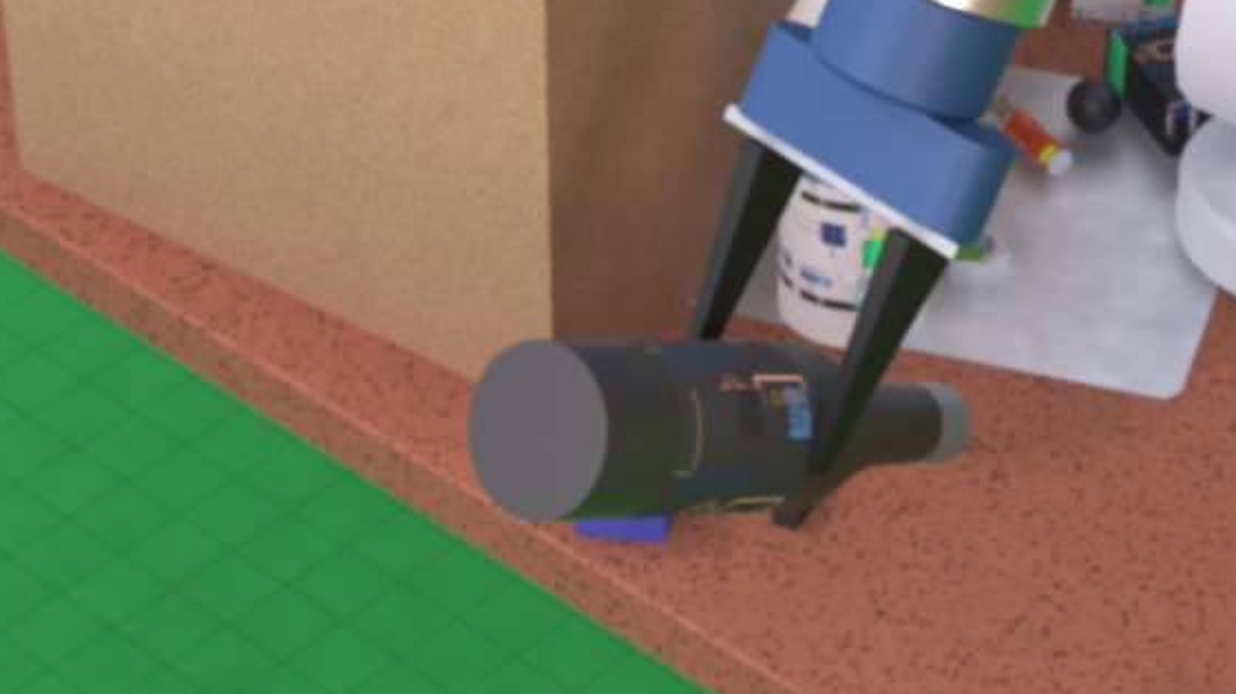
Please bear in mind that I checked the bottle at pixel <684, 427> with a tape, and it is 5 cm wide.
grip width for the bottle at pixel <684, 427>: 5 cm
